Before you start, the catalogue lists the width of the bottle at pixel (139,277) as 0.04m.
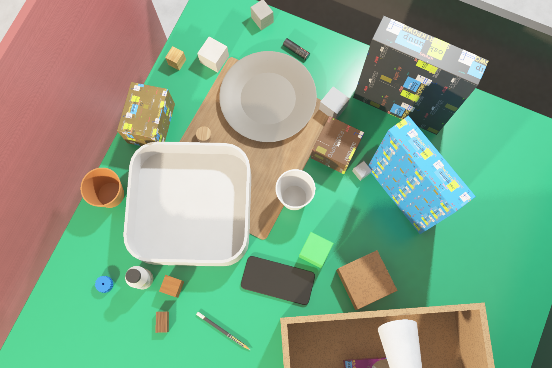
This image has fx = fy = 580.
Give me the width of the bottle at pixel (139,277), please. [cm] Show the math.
Actual span ≈ 4.0 cm (given)
Answer: 4.0 cm
